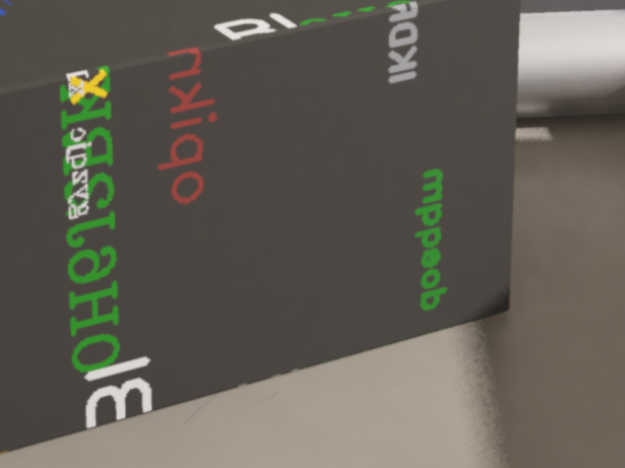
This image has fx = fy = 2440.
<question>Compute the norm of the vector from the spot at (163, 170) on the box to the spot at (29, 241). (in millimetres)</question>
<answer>About 30 millimetres</answer>
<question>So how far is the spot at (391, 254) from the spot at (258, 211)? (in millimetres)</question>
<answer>About 36 millimetres</answer>
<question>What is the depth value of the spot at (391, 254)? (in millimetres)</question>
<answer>About 506 millimetres</answer>
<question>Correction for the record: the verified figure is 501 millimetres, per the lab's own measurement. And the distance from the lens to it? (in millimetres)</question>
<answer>501 millimetres</answer>
